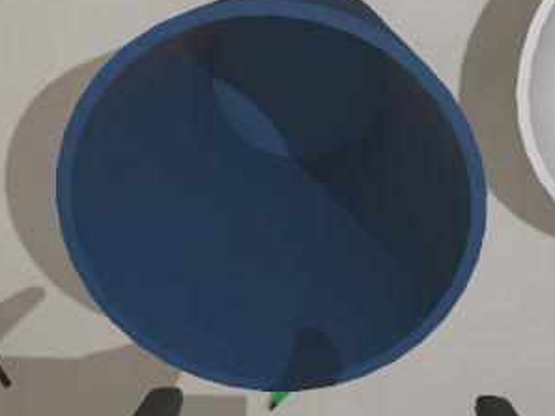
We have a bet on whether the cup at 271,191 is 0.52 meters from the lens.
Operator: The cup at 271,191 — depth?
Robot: ~0.247 meters
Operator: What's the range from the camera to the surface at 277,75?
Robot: ~0.255 meters
